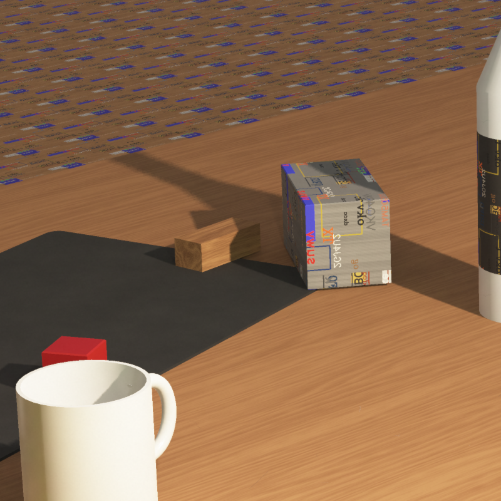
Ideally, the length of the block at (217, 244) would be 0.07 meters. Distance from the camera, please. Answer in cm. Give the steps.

Physical size ≈ 8.3 cm
Endpoints: (175, 259), (259, 229)
Size in the image = sqrt((259 - 175)^2 + (259 - 229)^2) = 89 px
Focal length ≈ 2390 px
Depth = focal length * physical size / size in the image = 2390 * 8.3 / 89 = 222.9 cm
